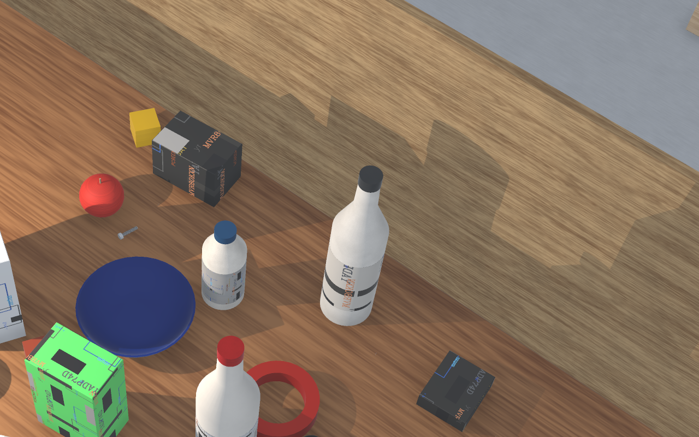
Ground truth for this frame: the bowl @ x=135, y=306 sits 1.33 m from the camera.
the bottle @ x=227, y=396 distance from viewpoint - 1.08 m
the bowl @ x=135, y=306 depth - 1.33 m
